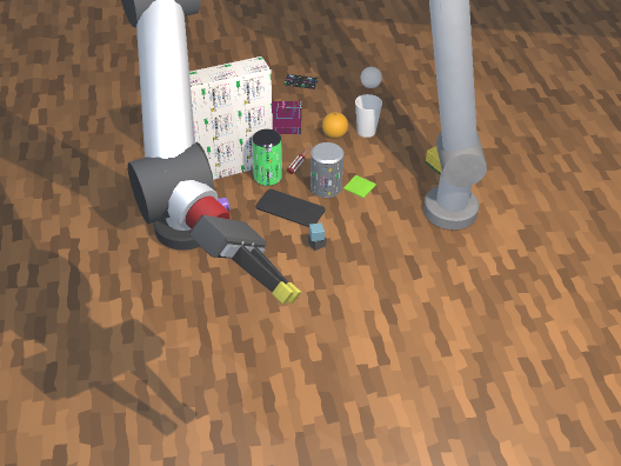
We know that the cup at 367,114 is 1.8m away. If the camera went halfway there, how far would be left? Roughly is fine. 0.9m
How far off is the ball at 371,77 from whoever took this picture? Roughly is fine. roughly 2m
